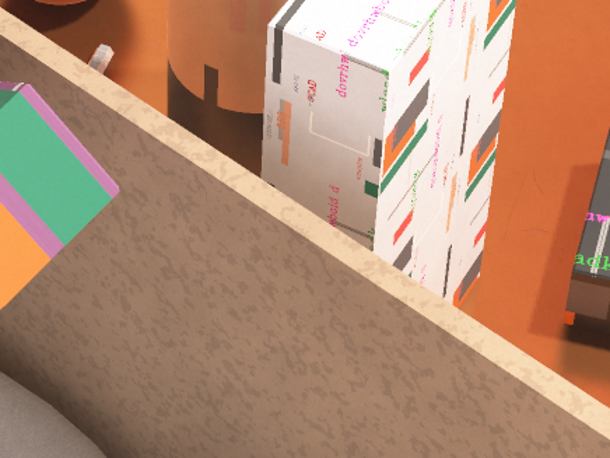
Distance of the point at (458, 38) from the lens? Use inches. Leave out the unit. 32
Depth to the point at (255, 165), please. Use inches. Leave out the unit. 37
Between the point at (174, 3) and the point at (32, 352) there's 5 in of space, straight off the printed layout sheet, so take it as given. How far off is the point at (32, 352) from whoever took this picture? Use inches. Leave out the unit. 33
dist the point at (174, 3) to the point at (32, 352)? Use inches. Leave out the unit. 5
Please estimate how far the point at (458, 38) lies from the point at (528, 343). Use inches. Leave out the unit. 6
